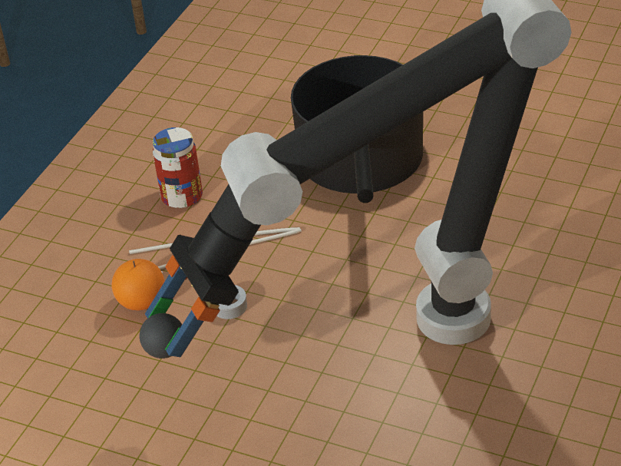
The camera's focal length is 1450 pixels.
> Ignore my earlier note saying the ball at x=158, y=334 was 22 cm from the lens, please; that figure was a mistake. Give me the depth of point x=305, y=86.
Approximately 224 cm.
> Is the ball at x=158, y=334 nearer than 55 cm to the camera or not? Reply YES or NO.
NO
